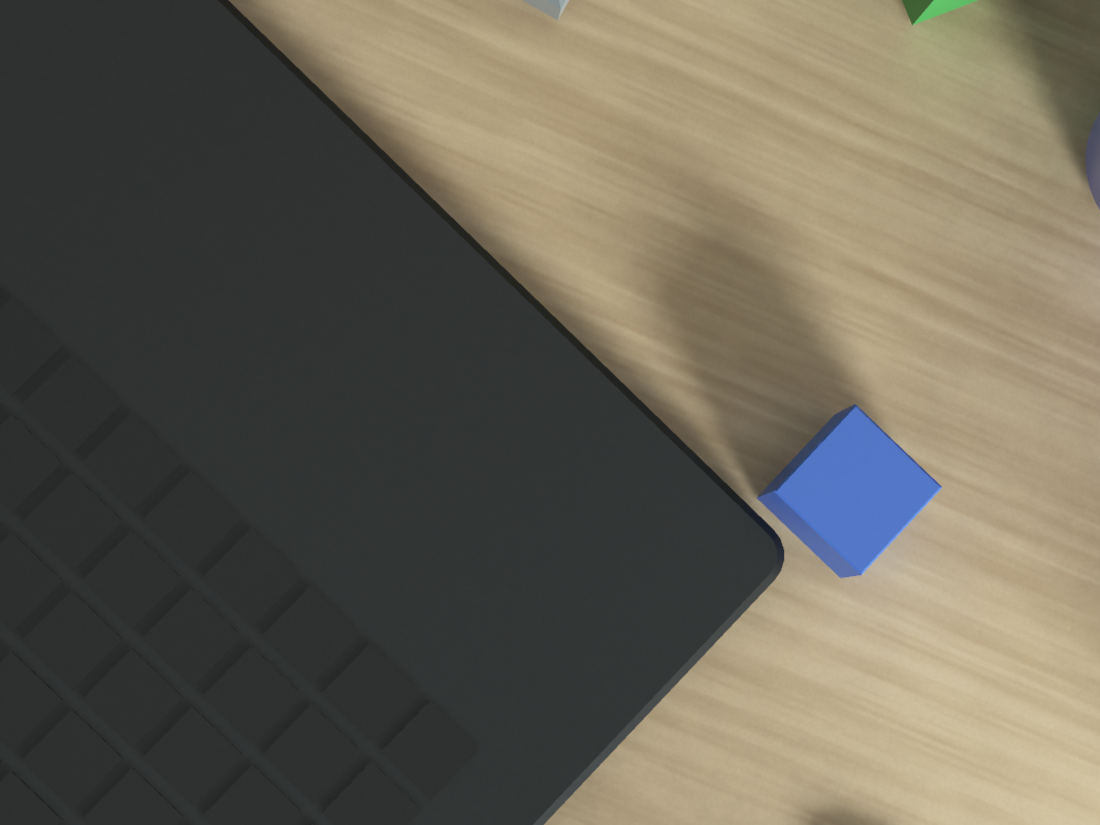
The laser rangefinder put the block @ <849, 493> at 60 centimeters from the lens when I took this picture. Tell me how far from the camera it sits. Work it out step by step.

Depth ≈ 60.0 cm (given)
So the depth is 60.0 cm.
